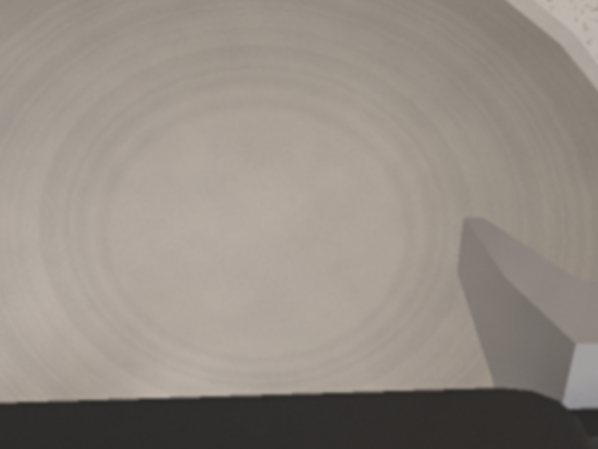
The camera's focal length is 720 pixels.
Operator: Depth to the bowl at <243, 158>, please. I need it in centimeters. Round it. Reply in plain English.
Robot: The depth of the bowl at <243, 158> is 19 centimetres.
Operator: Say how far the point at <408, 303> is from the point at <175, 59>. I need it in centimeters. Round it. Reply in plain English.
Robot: Measured point to point, the point at <408, 303> and the point at <175, 59> are 10 centimetres apart.
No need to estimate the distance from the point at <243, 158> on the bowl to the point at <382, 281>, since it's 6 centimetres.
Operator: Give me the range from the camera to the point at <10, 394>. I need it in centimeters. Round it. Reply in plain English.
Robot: The point at <10, 394> sits 22 centimetres from the camera.
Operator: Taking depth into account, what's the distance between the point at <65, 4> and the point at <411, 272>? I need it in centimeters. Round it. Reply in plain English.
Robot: Going straight from the point at <65, 4> to the point at <411, 272> covers 13 centimetres.
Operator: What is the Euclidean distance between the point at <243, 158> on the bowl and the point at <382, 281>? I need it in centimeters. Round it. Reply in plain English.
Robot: As the crow flies, the point at <243, 158> on the bowl to the point at <382, 281> is 6 centimetres.
